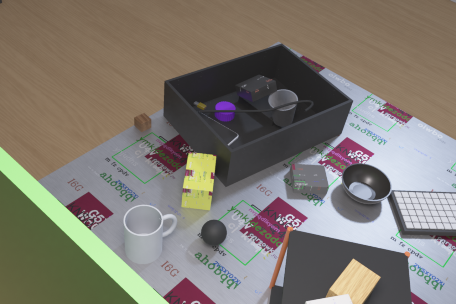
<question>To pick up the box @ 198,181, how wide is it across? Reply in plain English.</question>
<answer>That'd be about 66 millimeters.</answer>
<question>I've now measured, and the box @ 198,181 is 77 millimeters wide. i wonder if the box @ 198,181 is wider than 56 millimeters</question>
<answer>Yes.</answer>
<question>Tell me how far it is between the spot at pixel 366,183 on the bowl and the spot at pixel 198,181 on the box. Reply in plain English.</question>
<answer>It comes to 514 millimeters.</answer>
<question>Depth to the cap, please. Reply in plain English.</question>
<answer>1637 millimeters from the camera.</answer>
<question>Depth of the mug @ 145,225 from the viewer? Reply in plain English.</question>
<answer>Depth: 1290 millimeters.</answer>
